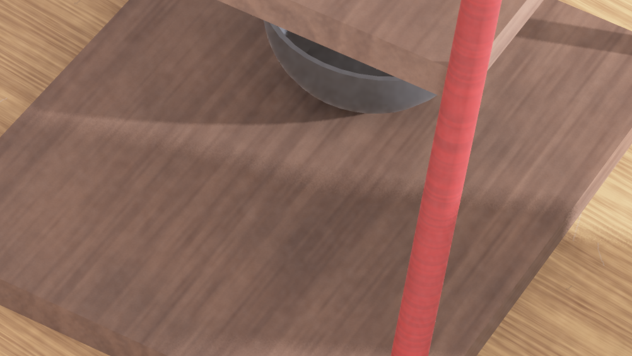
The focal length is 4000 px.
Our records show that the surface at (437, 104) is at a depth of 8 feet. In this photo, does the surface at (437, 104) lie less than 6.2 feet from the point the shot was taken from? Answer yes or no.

no

